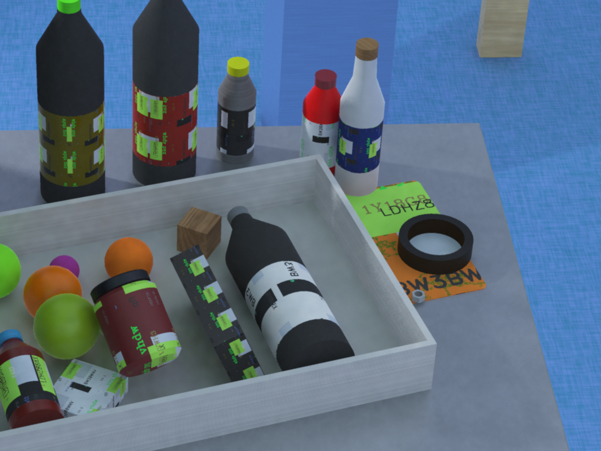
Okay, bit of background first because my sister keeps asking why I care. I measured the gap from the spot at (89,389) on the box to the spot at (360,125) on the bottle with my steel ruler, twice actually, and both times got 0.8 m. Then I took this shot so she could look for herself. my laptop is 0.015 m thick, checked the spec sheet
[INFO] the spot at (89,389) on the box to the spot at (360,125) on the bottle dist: 0.8 m
